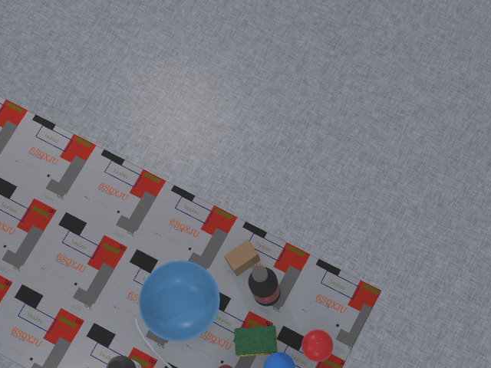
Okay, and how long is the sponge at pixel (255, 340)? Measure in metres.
around 0.09m
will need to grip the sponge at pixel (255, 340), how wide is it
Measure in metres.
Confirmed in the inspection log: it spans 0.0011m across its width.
It looks closer to 0.06m, so I'd double-check that 0.0011m.
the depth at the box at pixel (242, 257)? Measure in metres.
around 2.14m
